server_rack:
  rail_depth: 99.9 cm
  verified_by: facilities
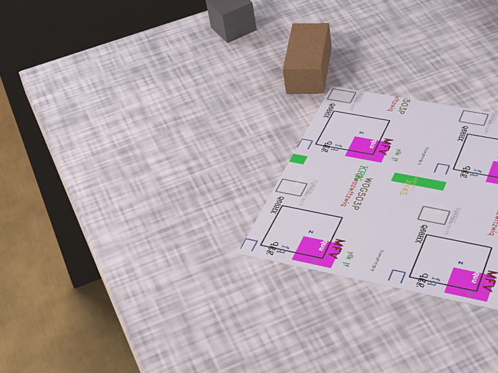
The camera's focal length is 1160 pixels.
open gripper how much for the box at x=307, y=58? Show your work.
Depth ≈ 103.3 cm
Endpoints: (285, 54), (329, 61)
Apparent size = √((329 − 285)² + (61 − 54)²) = 45 px
Physical size = depth × apparent size / focal length = 103.3 × 45 / 1160 = 4.0 cm
